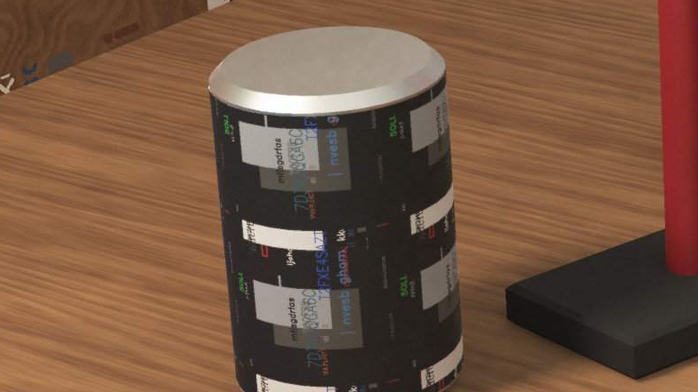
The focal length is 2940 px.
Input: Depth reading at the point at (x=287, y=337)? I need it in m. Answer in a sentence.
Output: Along the camera's viewing axis, the point at (x=287, y=337) is 0.915 metres out.
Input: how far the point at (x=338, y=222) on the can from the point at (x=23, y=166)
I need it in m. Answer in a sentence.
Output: Going straight from the point at (x=338, y=222) on the can to the point at (x=23, y=166) covers 0.295 metres.
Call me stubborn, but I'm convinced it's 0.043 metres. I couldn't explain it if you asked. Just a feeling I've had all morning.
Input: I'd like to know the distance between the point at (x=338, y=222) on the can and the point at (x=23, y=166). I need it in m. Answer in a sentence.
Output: Going straight from the point at (x=338, y=222) on the can to the point at (x=23, y=166) covers 0.295 metres.
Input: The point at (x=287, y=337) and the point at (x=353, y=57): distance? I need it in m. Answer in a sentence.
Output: The straight-line distance between the point at (x=287, y=337) and the point at (x=353, y=57) is 0.09 metres.
